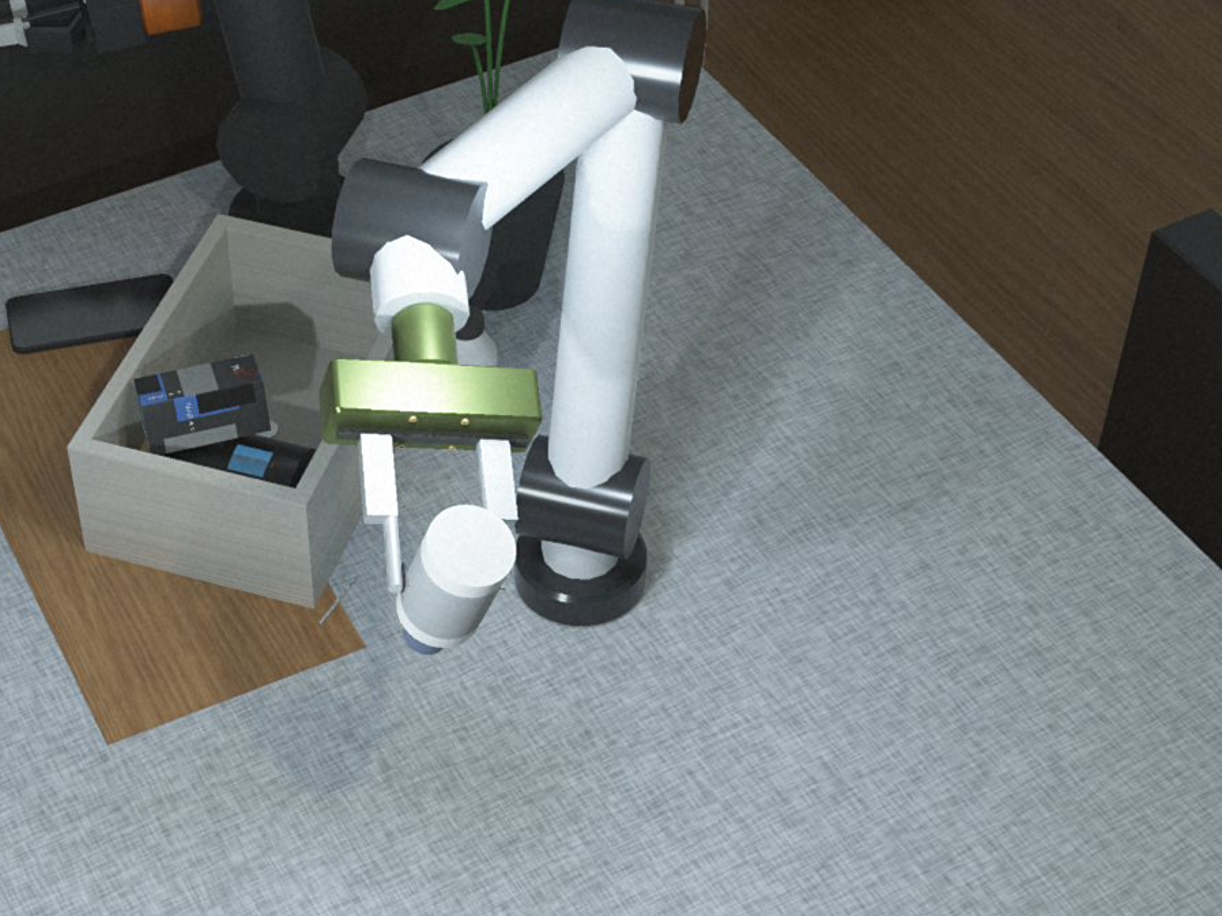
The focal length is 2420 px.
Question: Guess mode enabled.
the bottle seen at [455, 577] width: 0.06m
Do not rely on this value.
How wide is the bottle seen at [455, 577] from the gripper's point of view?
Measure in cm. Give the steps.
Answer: Depth ≈ 144.5 cm
Edges: (412, 561), (491, 600)
Span in the image = √((491 - 412)² + (600 - 561)²) = 88 px
Physical span = depth · span in the image / focal length = 144.5 · 88 / 2420 = 5.3 cm
